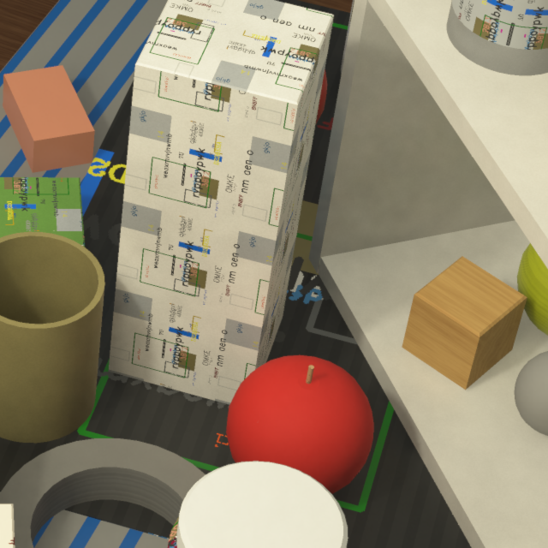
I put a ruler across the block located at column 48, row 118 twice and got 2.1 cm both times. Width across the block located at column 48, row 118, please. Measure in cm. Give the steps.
Real size: about 2.1 cm (as stated)
Answer: 2.1 cm
